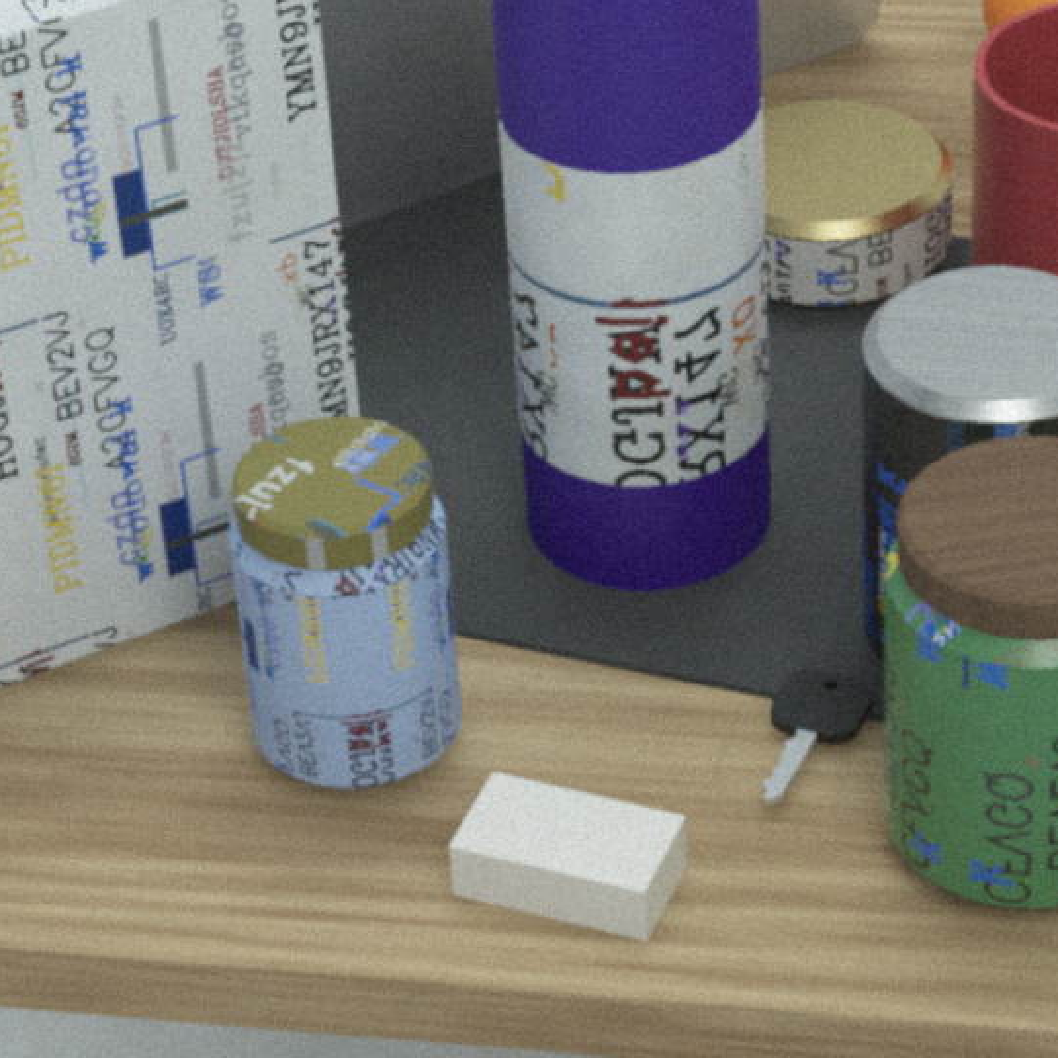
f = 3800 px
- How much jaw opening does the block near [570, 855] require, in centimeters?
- 3.7 cm
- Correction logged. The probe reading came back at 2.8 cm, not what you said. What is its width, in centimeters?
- 2.8 cm
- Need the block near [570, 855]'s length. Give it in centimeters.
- 4.7 cm
